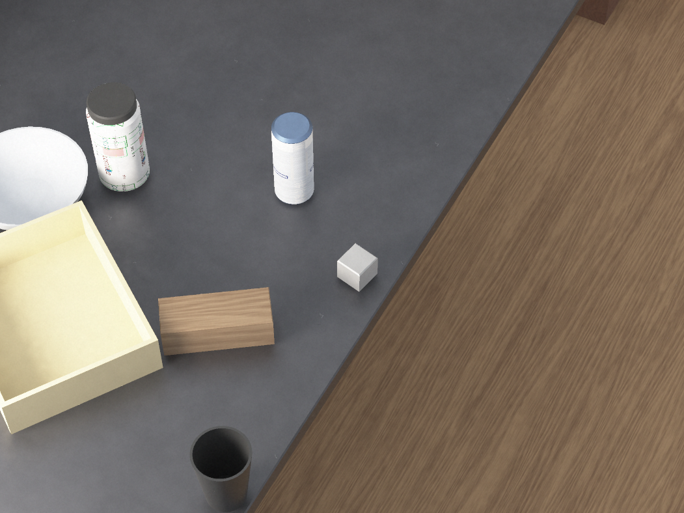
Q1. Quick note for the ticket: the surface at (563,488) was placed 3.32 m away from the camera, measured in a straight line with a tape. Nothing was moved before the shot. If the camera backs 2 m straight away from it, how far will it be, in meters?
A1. 5.32 m.

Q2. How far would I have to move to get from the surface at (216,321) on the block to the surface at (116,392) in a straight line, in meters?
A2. 0.21 m.

